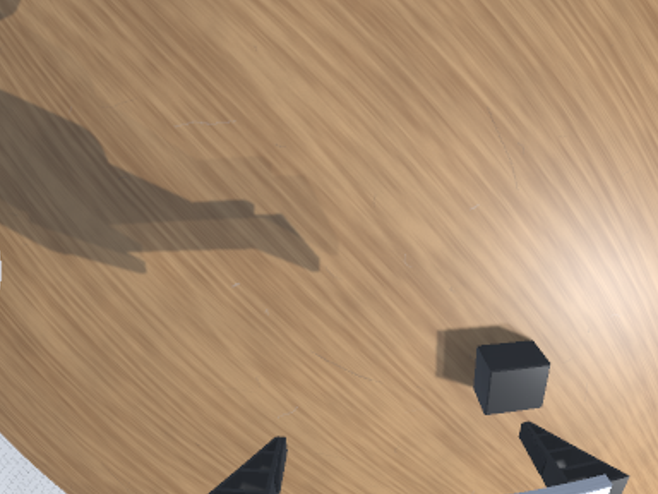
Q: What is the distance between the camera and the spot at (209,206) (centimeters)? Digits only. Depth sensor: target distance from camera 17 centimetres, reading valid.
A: 17
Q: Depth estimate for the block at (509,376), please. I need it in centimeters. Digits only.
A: 16
